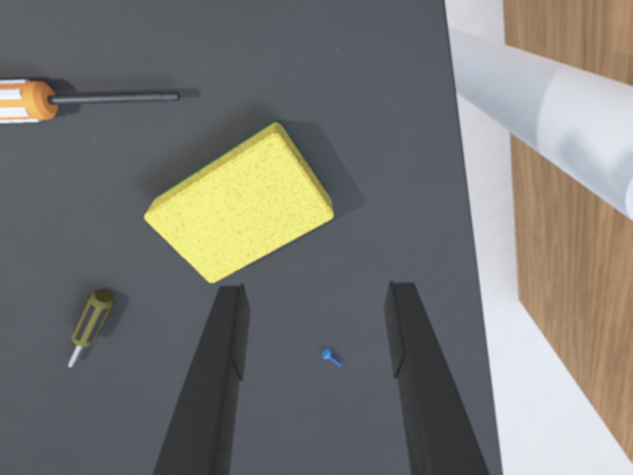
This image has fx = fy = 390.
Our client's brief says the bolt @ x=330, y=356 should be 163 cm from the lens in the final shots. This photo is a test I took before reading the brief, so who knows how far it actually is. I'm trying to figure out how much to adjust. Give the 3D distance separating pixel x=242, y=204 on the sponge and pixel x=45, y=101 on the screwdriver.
approximately 13.6 cm
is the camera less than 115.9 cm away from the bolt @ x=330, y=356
yes
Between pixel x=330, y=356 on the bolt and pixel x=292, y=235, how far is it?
approximately 17.3 cm
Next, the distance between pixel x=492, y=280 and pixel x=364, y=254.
approximately 114.2 cm
